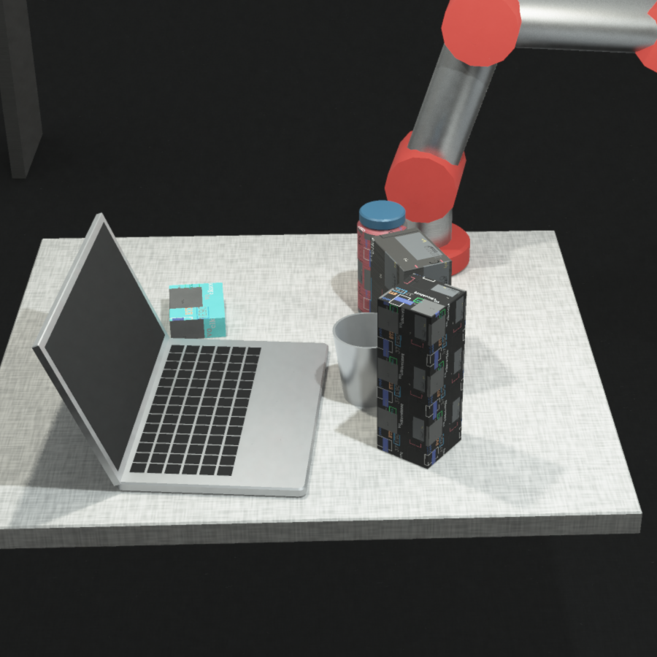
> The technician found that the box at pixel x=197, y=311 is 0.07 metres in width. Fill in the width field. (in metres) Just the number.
0.07
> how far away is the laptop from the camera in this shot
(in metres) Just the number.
1.82
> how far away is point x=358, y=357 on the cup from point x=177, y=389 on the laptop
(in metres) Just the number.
0.23
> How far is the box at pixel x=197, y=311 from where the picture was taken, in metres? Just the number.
1.95
